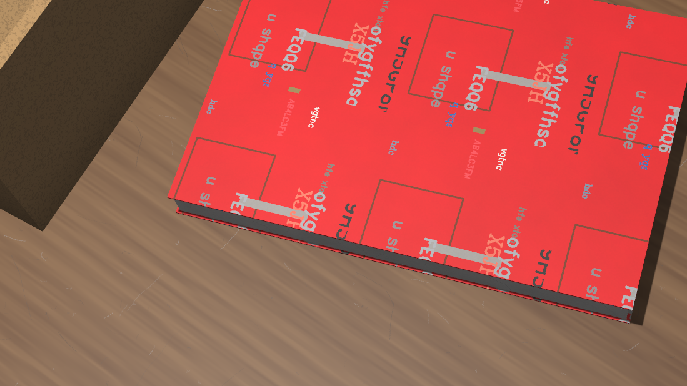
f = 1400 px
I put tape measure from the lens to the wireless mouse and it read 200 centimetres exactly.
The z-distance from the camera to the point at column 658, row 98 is 69.1 centimetres.
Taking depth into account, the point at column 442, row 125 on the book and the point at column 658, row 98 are 10.7 centimetres apart.
